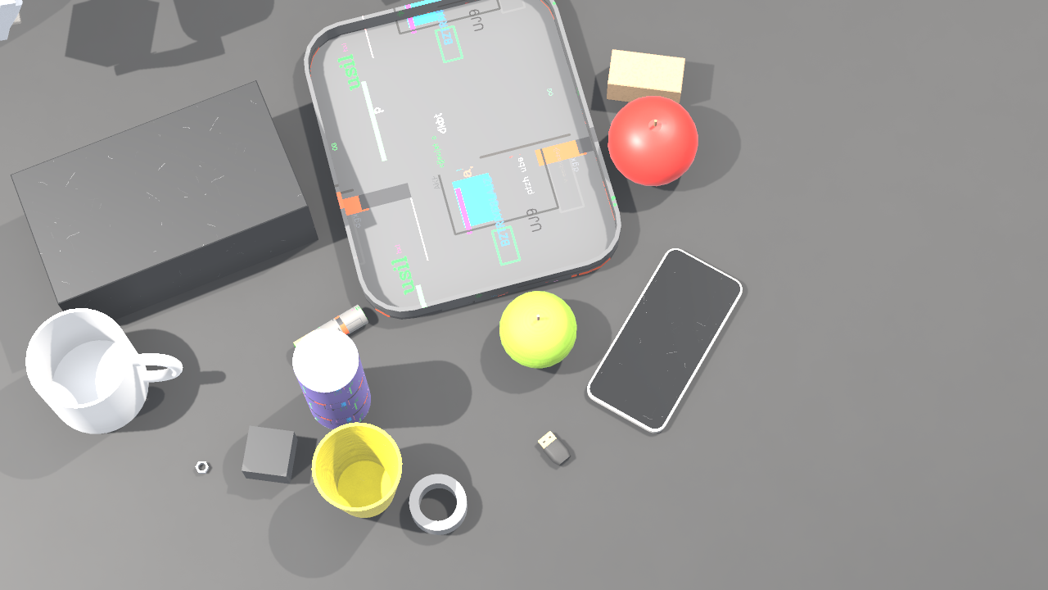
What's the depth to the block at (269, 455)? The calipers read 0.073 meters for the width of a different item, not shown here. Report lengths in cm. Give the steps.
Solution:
Actual span ≈ 4.2 cm
Edge pixels: (244, 450), (294, 458)
Span in pixels = √((294 - 244)² + (458 - 450)²) = 51 px
Focal length ≈ 2100 px
Depth = focal length × actual span / span in pixels = 2100 × 4.2 / 51 = 172.9 cm
